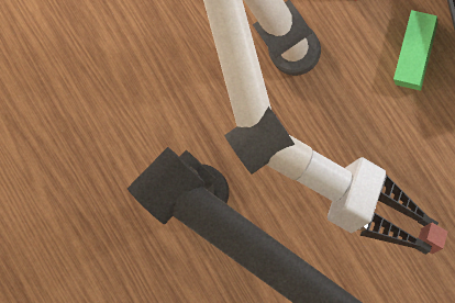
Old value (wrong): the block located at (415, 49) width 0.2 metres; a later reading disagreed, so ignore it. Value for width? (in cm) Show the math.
Distance from the camera ≈ 243.9 cm
Endpoints: (403, 46), (429, 53)
Size in pixels = √((429 - 403)² + (53 - 46)²) = 27 px
Focal length ≈ 1440 px
True size = distance from the camera · size in pixels / focal length = 243.9 · 27 / 1440 = 4.6 cm
